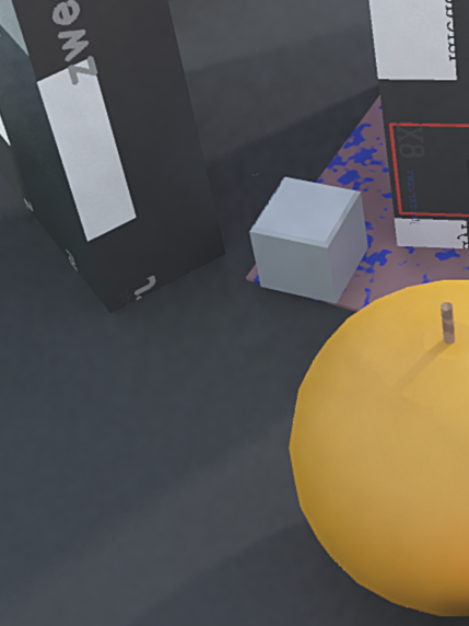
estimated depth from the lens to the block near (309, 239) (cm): 41
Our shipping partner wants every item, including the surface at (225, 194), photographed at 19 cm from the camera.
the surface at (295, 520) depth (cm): 37
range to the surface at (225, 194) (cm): 47
